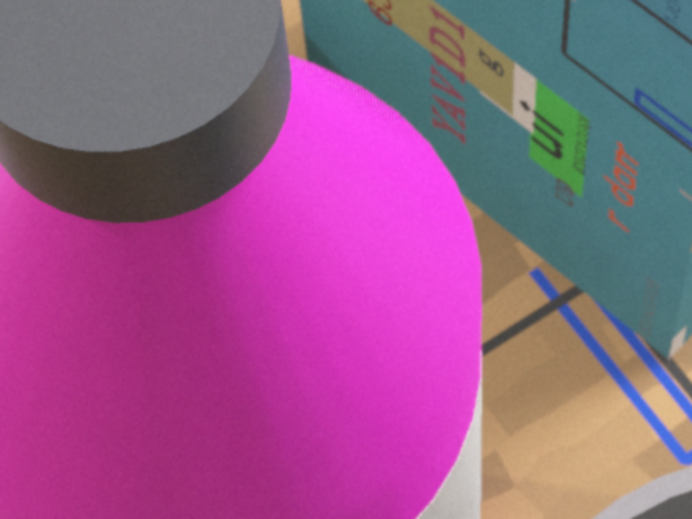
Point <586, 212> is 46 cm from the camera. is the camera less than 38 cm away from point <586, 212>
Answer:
Nope
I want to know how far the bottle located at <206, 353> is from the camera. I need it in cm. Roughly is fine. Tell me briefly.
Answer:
27 cm from the camera.
